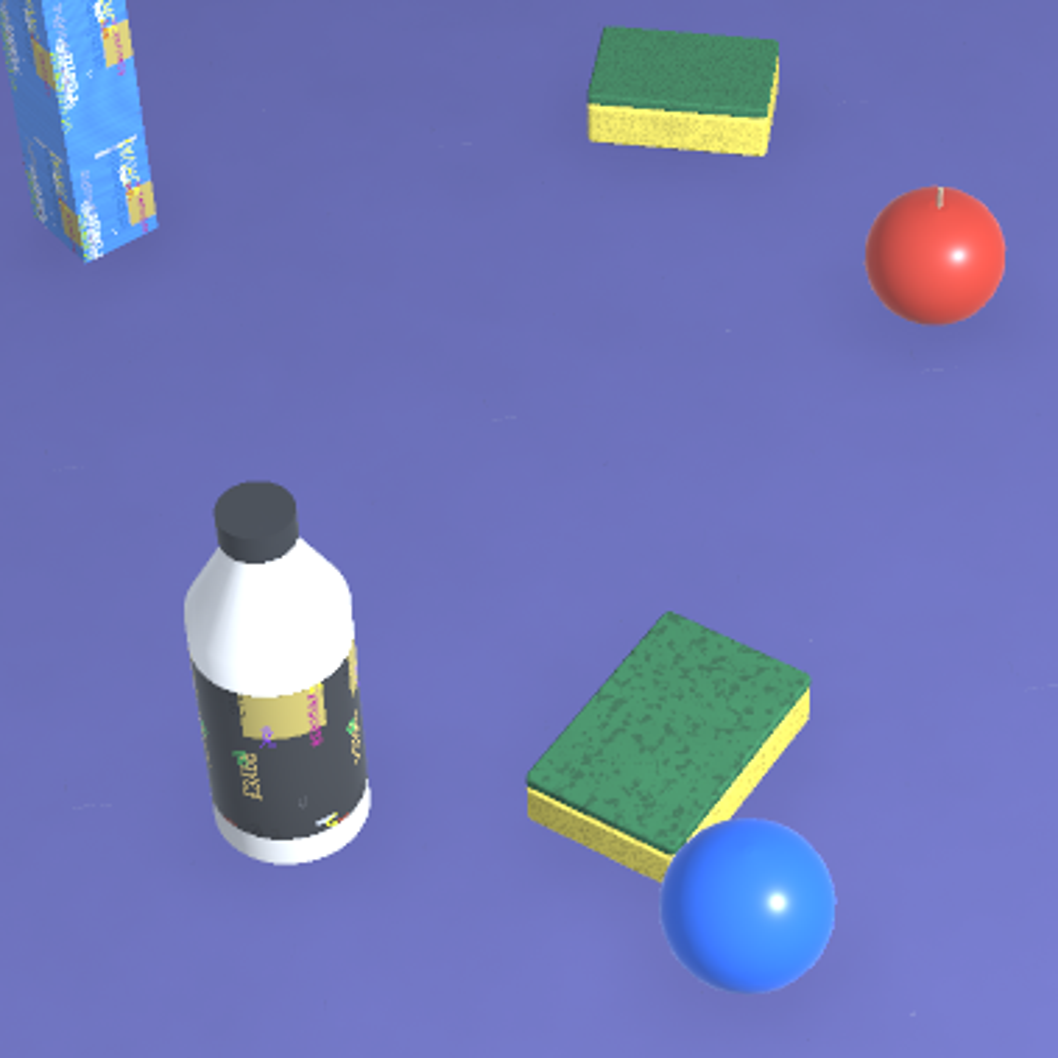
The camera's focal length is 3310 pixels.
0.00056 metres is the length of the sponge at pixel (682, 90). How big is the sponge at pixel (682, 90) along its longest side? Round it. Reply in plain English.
0.00056 metres can't be right. It looks like about 0.1 metres.
